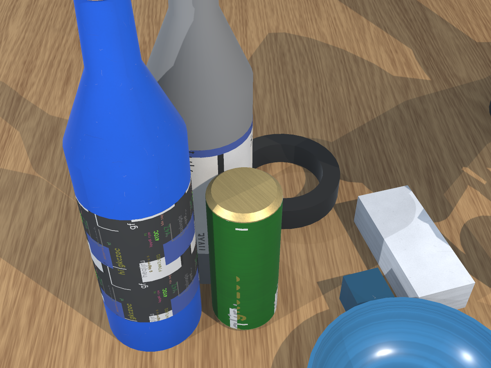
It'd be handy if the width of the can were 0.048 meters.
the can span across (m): 0.051
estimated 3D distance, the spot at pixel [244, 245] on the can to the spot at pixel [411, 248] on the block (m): 0.167
